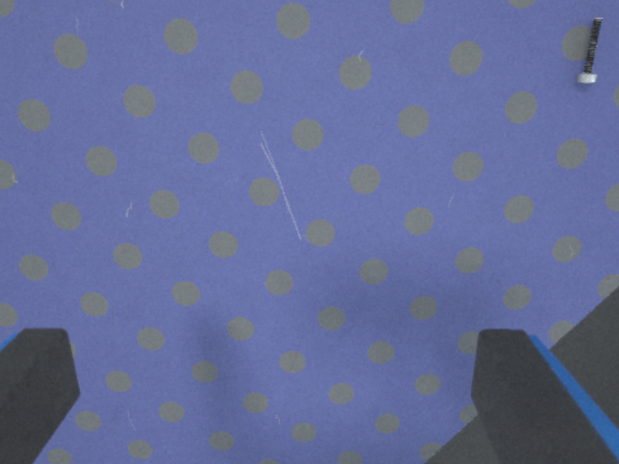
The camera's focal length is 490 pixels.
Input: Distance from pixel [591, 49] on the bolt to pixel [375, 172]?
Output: about 0.077 metres
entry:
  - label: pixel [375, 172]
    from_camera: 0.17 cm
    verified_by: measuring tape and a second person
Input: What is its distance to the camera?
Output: 0.17 cm can't be right. It looks like about 0.17 metres.
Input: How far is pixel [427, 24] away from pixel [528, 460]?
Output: about 0.128 metres
